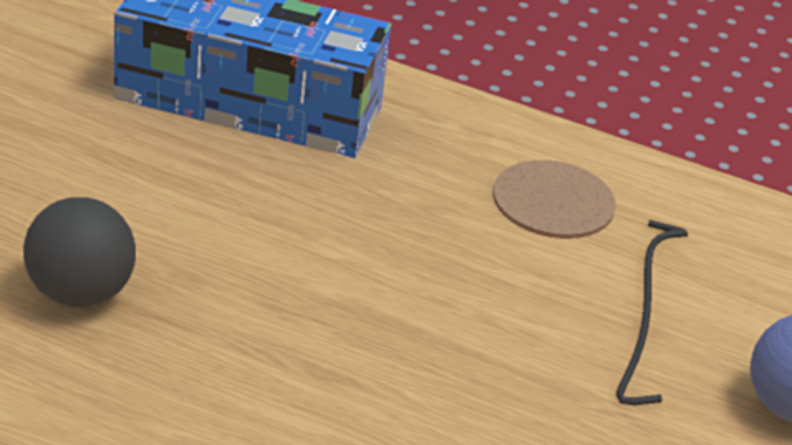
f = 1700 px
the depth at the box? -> The camera is separated from the box by 116 centimeters.
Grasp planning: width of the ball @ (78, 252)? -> The width across the ball @ (78, 252) works out to 6.4 centimeters.
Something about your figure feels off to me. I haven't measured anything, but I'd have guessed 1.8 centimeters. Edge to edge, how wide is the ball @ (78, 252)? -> The ball @ (78, 252) has a width of 6.4 centimeters.
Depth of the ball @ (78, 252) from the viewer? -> The range from the camera to the ball @ (78, 252) is 98.9 centimeters.
